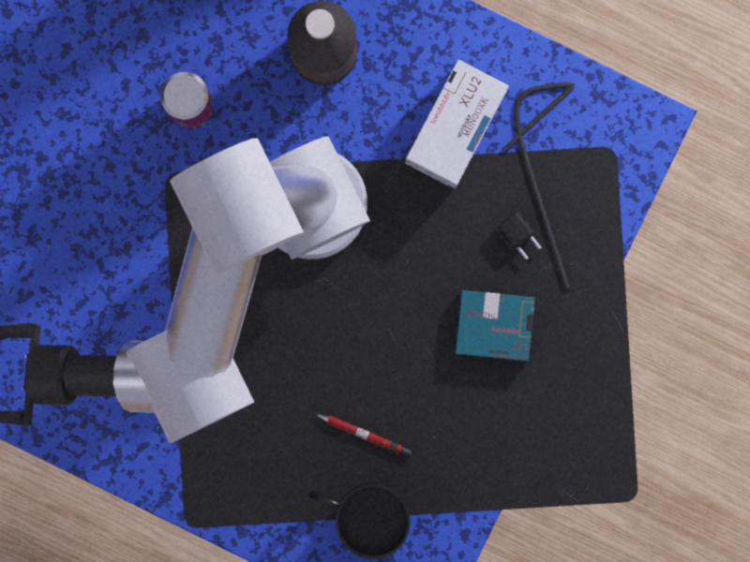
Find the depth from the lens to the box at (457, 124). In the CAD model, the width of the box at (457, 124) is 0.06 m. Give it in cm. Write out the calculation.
Real size = 6.0 cm (given)
Edges: (431, 111), (481, 137)
Size in the image = √((481 − 431)² + (137 − 111)²) = 56 px
Focal length ≈ 3370 px
Distance from the camera = focal length × real size ÷ size in the image = 3370 × 6.0 ÷ 56 = 361.1 cm
